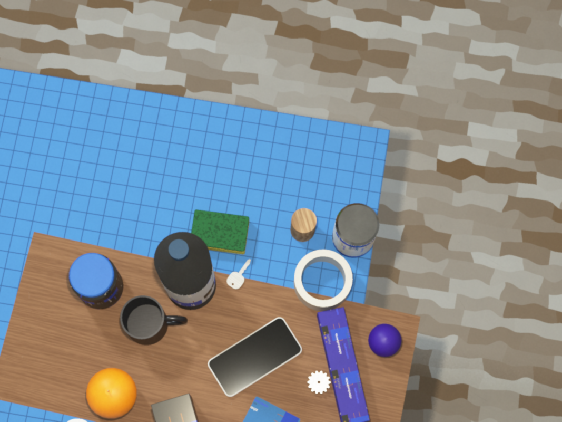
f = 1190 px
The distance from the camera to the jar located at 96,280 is 2 meters.
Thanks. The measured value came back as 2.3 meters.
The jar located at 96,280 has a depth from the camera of 2.3 meters.
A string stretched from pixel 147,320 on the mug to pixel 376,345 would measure 0.5 meters.
